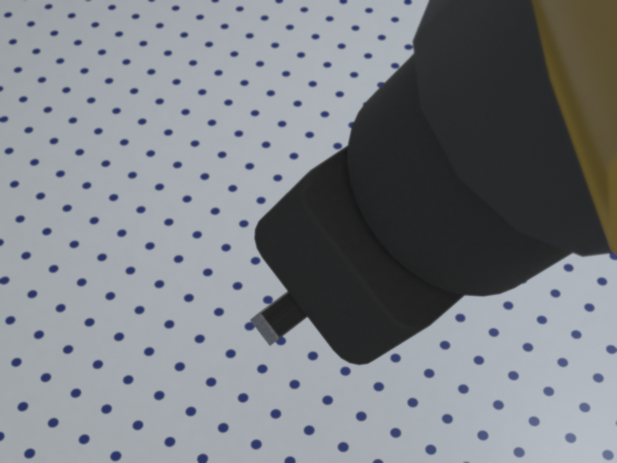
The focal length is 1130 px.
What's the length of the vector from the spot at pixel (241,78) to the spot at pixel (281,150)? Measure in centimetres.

19.6

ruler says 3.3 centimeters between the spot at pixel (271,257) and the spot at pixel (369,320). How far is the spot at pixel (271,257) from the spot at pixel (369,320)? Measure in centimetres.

3.3

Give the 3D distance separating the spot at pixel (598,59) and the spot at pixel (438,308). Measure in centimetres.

11.8

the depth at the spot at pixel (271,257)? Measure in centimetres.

29.7

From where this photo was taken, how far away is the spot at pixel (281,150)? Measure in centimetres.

201.5

